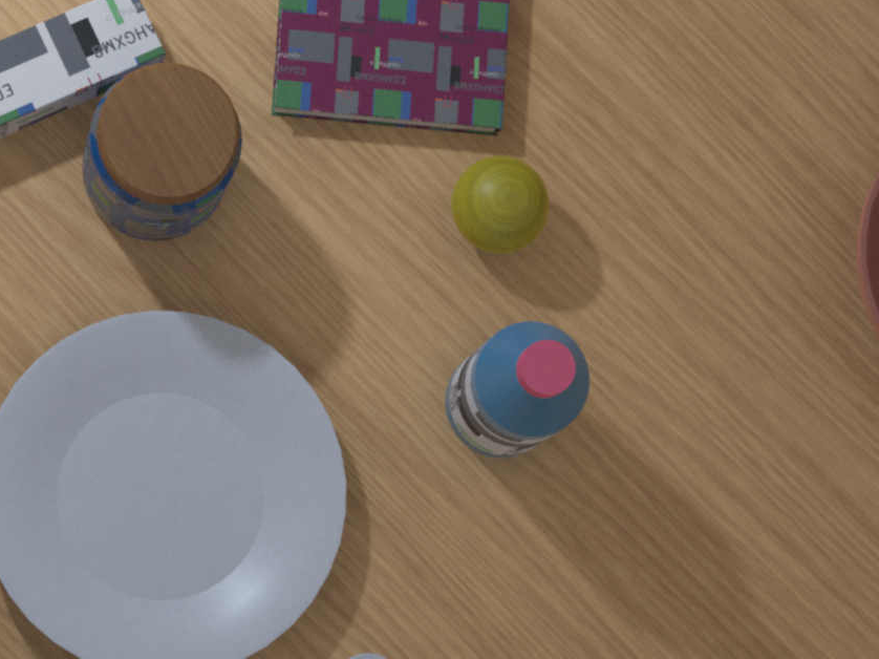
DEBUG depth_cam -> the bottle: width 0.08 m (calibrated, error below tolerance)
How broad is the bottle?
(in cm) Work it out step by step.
True size ≈ 8.0 cm (as stated)
So the width is 8.0 cm.
